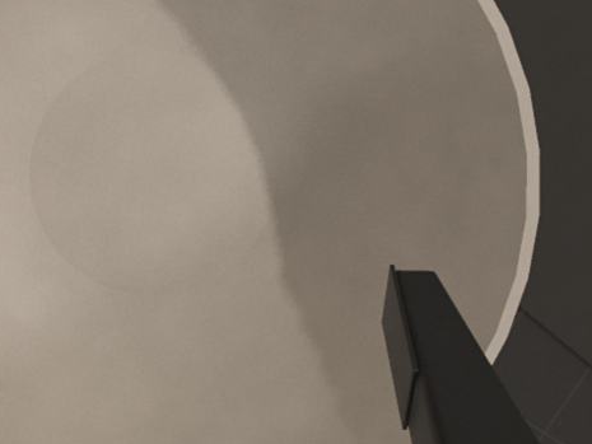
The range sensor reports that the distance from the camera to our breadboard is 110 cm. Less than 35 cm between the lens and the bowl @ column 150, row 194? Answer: Yes.
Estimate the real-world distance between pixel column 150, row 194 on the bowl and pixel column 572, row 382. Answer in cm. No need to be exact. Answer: ~15 cm.
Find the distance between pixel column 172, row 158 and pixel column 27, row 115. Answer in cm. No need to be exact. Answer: ~4 cm.
